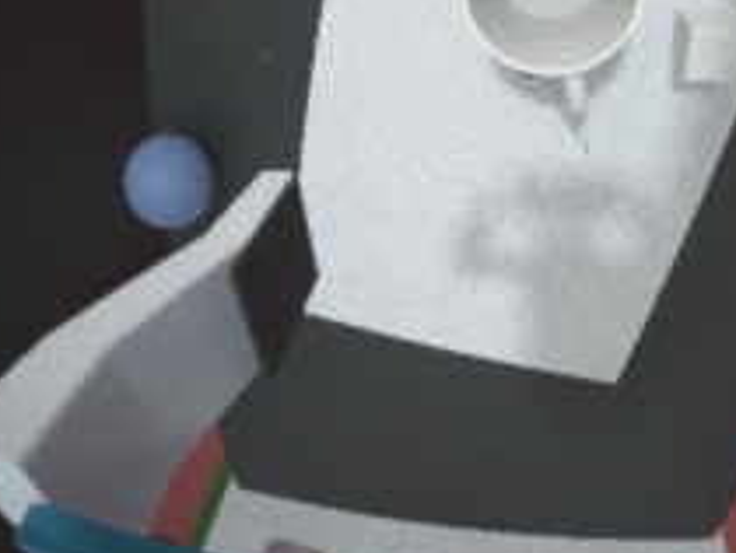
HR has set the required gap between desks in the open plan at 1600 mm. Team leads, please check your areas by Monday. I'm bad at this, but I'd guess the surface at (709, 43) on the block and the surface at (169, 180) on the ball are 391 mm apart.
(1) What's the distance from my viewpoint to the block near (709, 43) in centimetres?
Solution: 29 centimeters
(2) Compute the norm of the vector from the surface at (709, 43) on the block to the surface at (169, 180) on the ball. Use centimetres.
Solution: 34.9 centimeters
